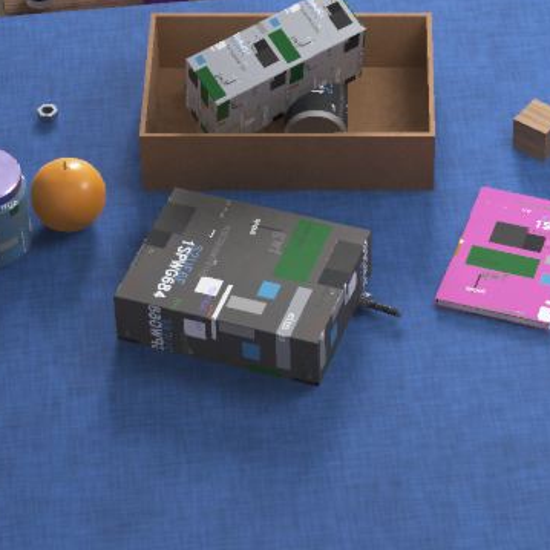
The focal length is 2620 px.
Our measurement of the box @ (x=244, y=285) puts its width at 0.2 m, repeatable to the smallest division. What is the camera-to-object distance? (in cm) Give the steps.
Physical span: about 20.0 cm (your figure)
Edge pixels: (135, 259), (353, 310)
Span in the image = sqrt((353 - 135)^2 + (310 - 259)^2) = 224 px
Distance = focal length * physical span / span in the image = 2620 * 20.0 / 224 = 233.9 cm
